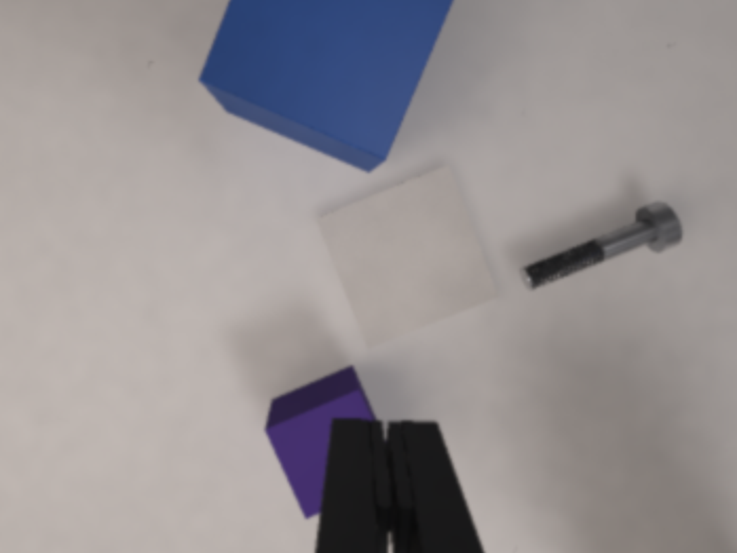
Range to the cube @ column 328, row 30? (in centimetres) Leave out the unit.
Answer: 14.6
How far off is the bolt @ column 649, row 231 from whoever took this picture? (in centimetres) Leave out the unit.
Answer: 19.5
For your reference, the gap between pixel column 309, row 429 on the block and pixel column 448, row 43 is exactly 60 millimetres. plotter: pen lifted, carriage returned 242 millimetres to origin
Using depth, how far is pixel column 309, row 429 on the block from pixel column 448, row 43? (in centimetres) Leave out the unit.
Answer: 6
